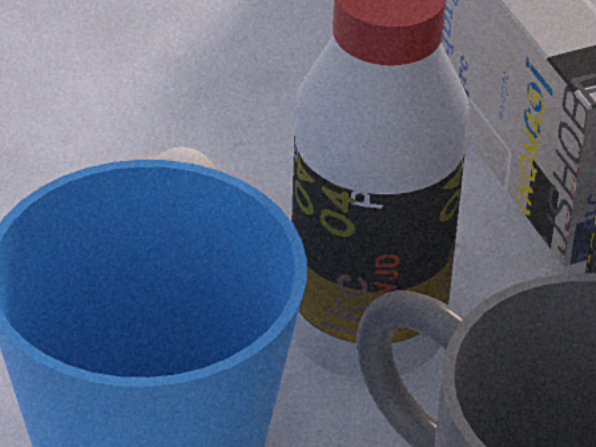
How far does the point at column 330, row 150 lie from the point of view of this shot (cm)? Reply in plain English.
55.6 cm from the camera.
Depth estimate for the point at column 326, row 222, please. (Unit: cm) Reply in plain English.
I'd say 57.4 cm.
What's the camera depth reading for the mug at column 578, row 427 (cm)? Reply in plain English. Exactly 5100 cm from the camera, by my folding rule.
Roughly 57.2 cm. The 5100 cm figure must have the wrong number or unit.
